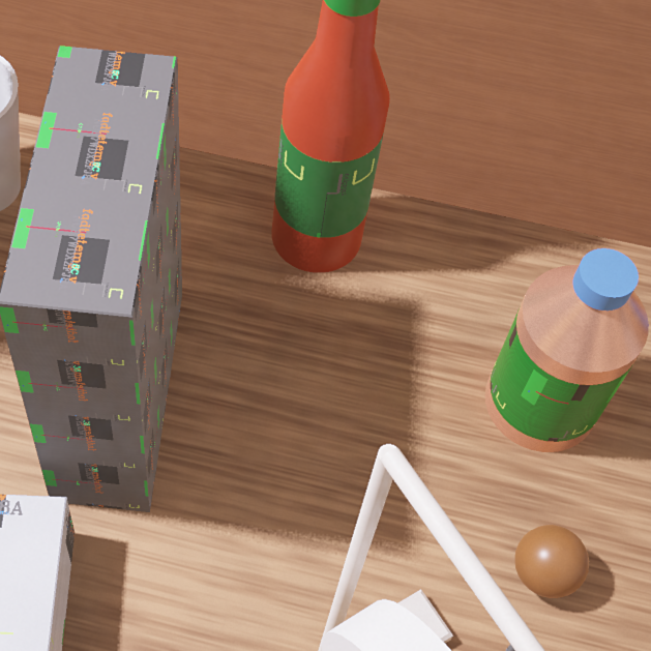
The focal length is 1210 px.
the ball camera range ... 652 millimetres.
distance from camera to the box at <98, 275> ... 525 millimetres.
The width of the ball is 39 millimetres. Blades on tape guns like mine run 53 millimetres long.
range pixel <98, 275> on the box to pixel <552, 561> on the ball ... 305 millimetres.
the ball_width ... 39 millimetres.
